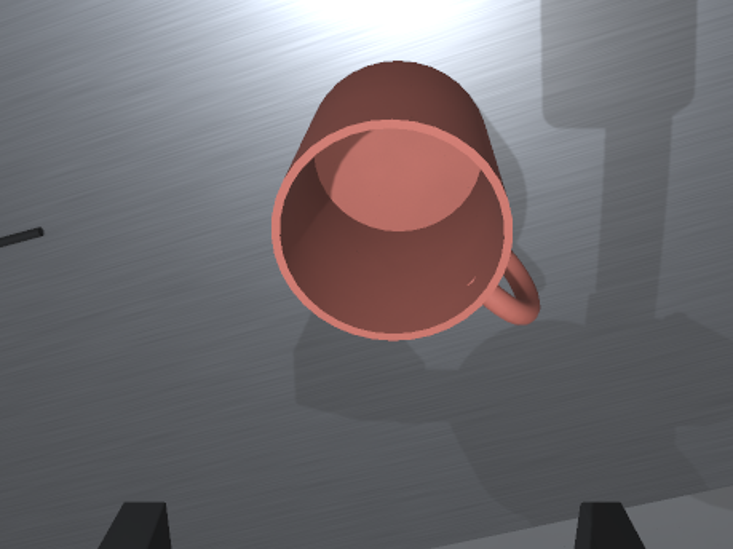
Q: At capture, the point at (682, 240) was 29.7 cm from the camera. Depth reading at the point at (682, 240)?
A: The camera is 29.7 cm from the point at (682, 240).
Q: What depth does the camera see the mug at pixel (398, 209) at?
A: That's 29.5 cm.
